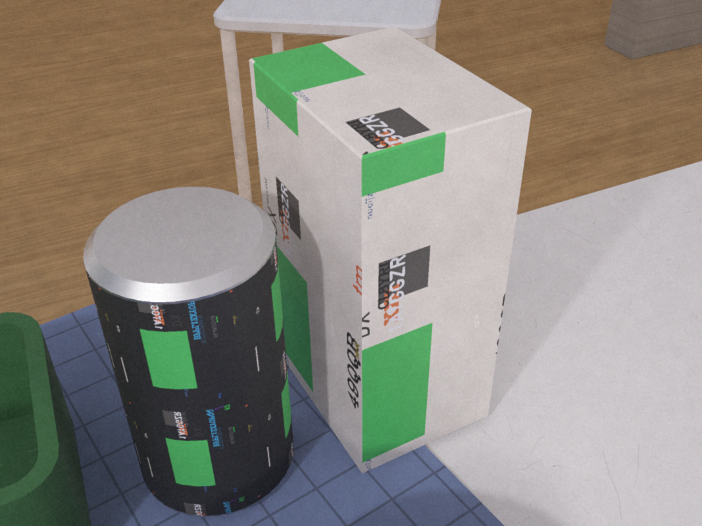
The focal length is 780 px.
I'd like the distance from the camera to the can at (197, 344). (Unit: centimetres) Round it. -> 26 centimeters
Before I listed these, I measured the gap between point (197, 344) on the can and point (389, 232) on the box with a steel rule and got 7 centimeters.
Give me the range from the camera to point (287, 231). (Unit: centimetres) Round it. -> 31 centimeters
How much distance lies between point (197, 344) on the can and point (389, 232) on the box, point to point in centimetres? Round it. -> 7 centimeters
